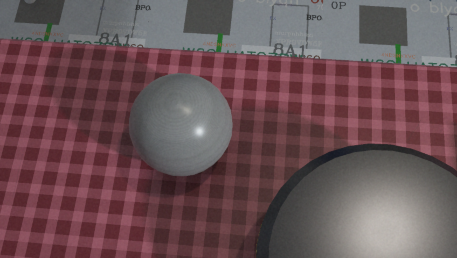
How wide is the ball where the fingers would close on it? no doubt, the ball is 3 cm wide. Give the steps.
Real size: about 3.0 cm (given)
There's nothing to calculate: the width is 3.0 cm.
